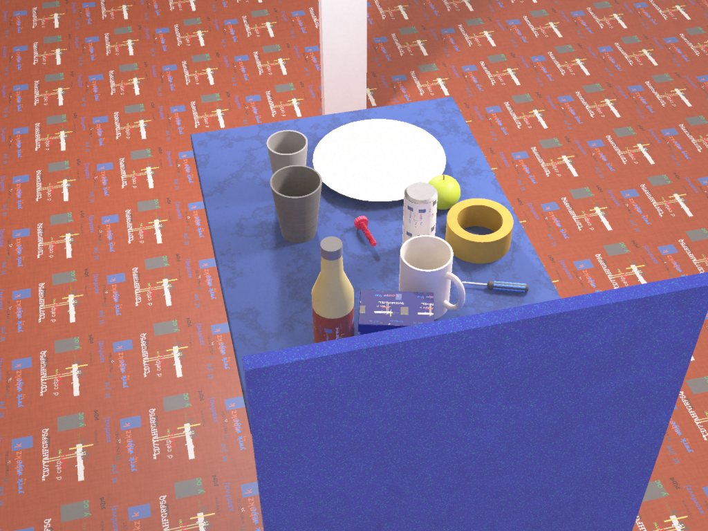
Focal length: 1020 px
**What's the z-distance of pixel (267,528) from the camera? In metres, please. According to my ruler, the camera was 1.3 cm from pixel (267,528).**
1.3 cm can't be right. It looks like about 1.3 m.

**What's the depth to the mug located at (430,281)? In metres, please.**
1.5 m.

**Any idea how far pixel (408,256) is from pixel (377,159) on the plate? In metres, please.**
0.3 m.

